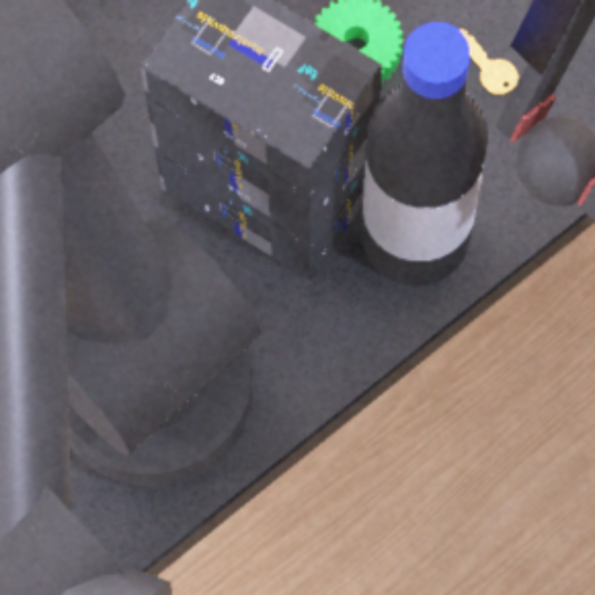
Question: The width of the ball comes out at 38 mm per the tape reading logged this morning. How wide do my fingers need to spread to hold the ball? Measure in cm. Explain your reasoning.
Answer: True size = 3.8 cm (given)
There's nothing to calculate: the width is 3.8 cm.
